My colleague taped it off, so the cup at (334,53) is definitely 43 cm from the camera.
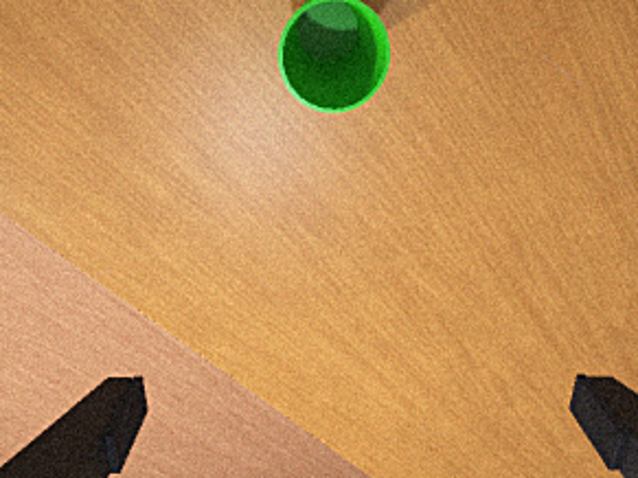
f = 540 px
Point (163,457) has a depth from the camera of 203 cm.
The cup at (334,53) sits 43 cm from the camera.
